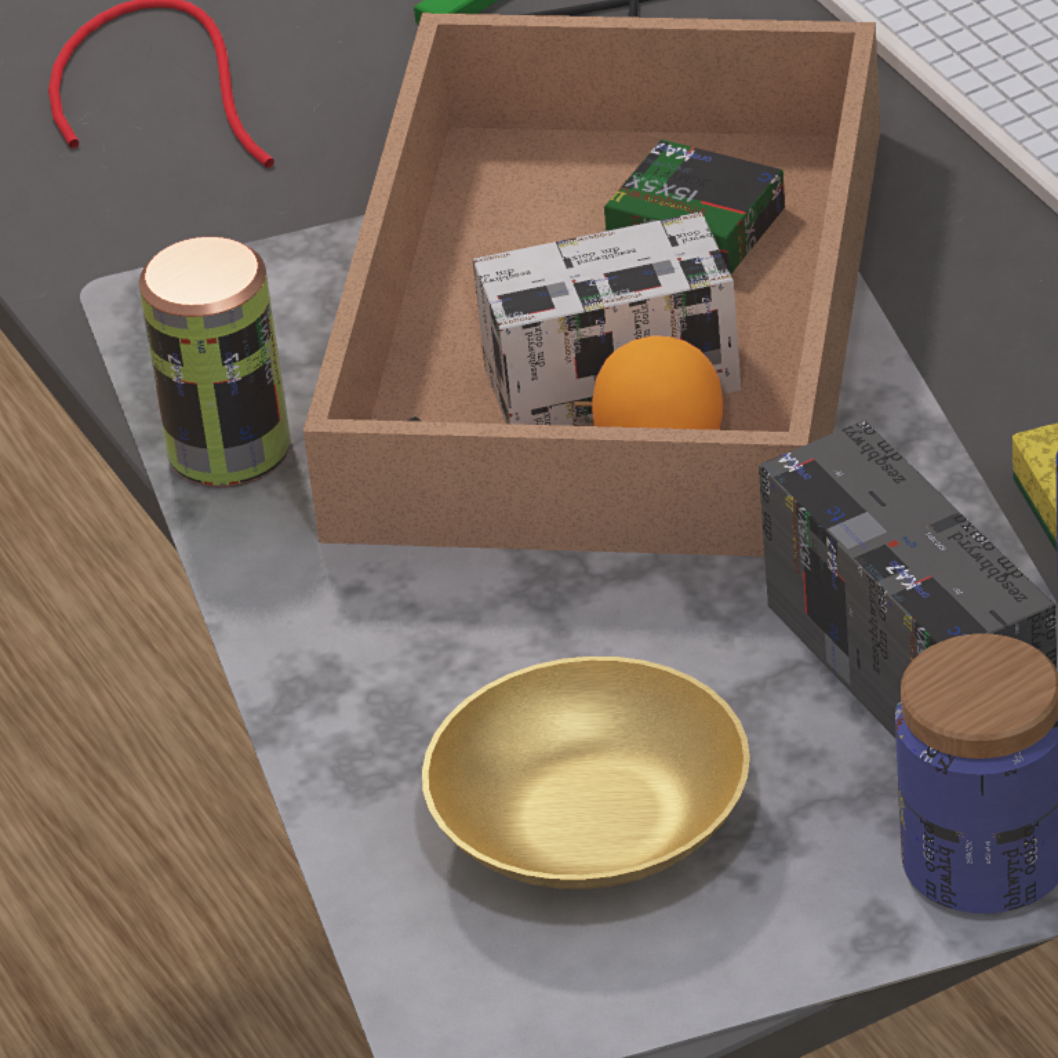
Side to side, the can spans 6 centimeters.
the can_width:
6 centimeters
